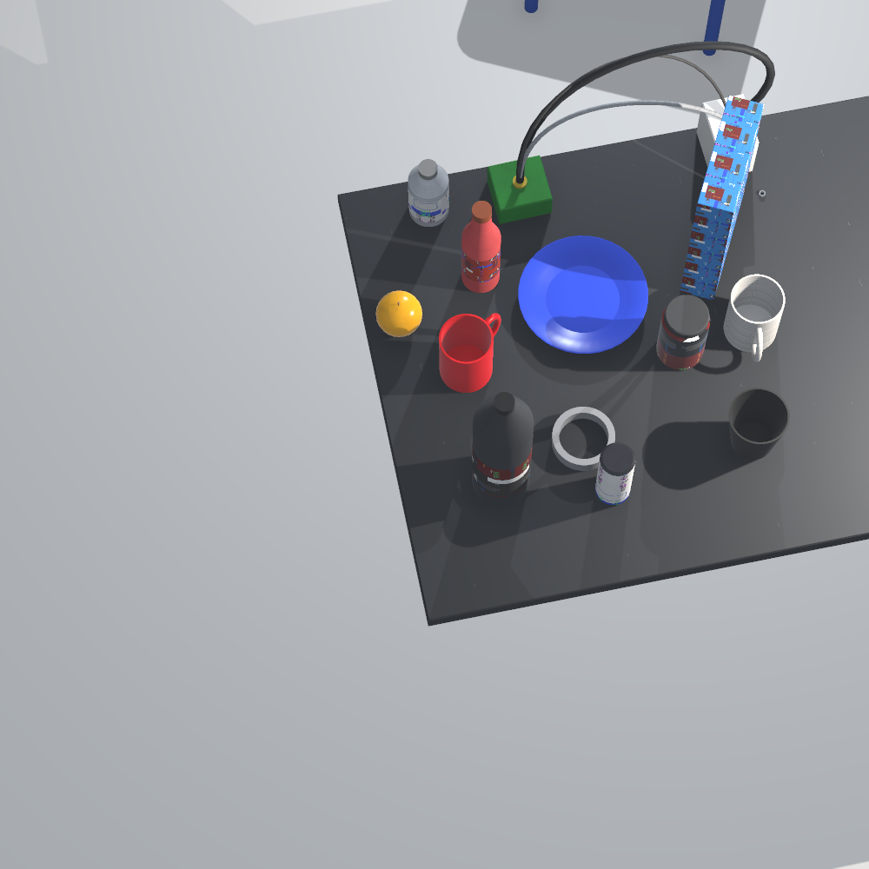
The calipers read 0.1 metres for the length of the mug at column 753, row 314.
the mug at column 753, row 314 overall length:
0.1 metres.
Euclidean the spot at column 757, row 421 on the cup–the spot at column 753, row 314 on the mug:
0.15 metres.
